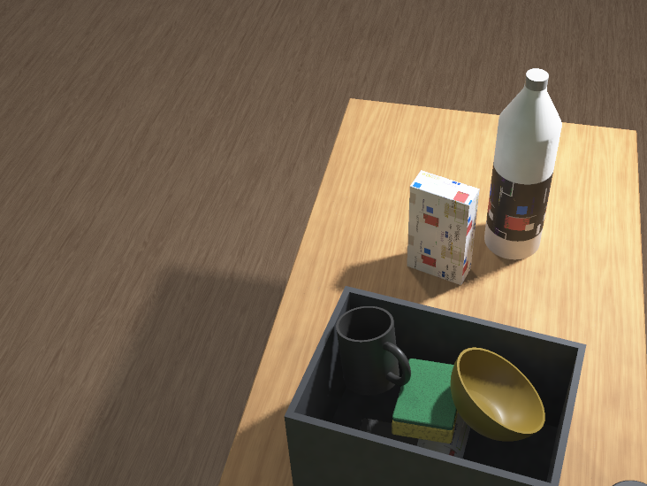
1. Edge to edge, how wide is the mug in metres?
0.069
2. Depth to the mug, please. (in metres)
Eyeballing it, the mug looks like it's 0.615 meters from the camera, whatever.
1.024
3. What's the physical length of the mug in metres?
0.105
